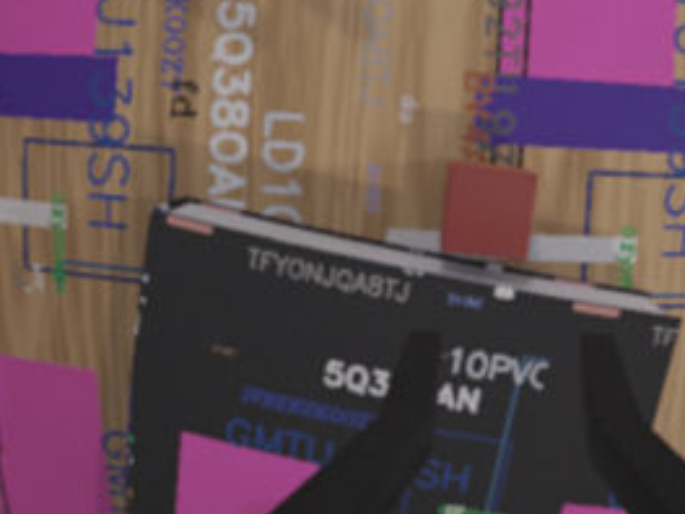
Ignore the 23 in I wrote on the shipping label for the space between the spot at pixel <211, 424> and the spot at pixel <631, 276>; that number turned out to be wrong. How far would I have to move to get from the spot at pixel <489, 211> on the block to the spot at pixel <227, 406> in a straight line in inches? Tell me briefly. Approximately 3.9 in.
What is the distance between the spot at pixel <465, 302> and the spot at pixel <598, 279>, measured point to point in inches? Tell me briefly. Estimated: 2.3 in.
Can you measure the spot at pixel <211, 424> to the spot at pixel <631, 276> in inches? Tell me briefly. About 5.7 in.
